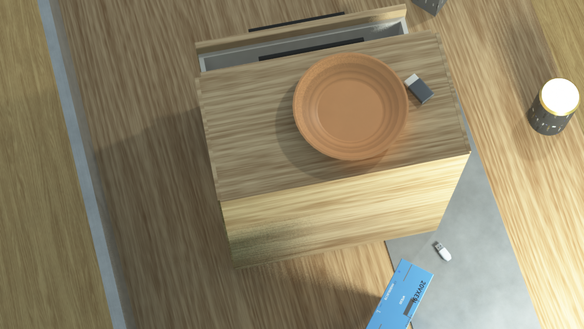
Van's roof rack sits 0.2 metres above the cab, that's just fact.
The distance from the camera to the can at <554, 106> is 2 metres.
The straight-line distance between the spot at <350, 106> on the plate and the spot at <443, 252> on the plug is 0.5 metres.
